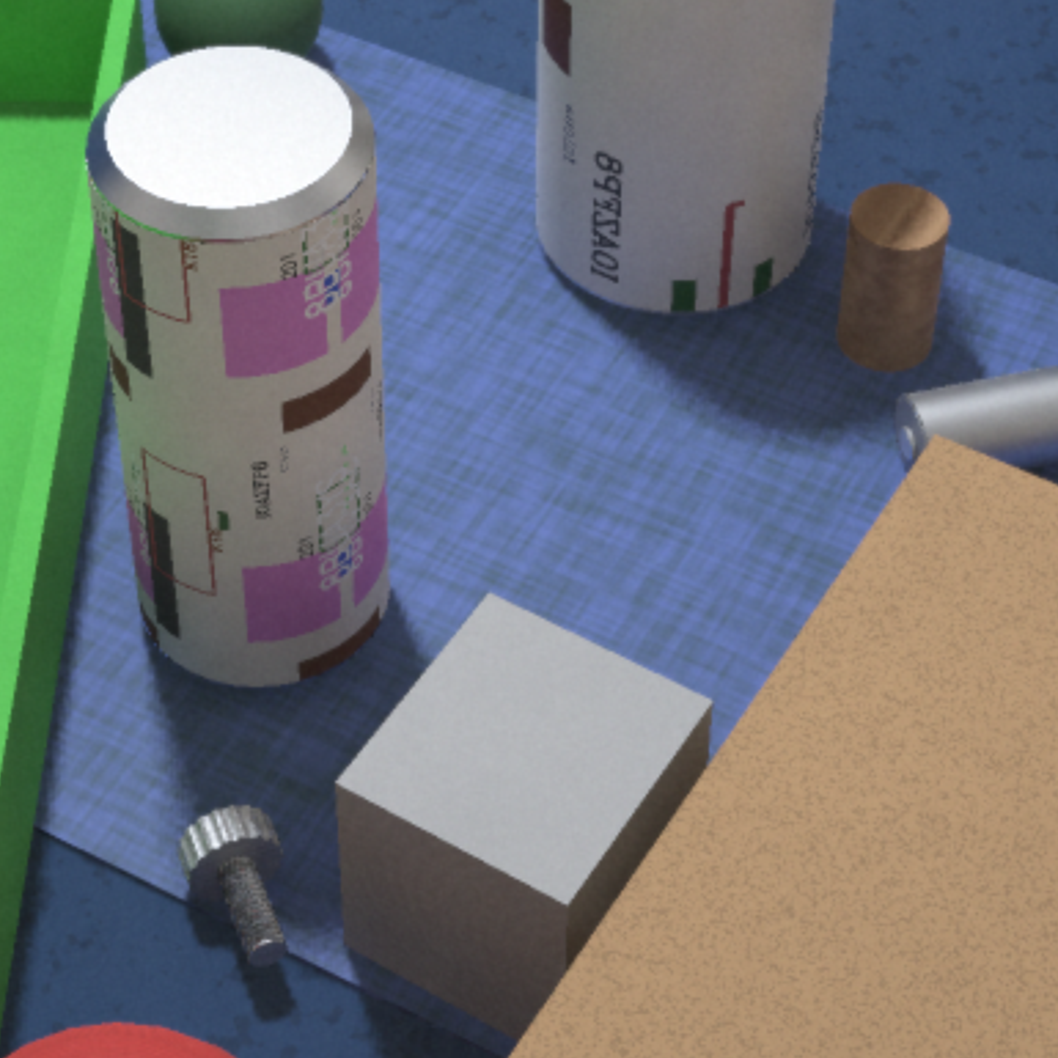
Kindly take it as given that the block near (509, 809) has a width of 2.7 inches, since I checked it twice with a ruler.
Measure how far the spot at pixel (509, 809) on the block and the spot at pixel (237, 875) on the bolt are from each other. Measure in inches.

3.4 inches

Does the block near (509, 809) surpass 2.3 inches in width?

yep

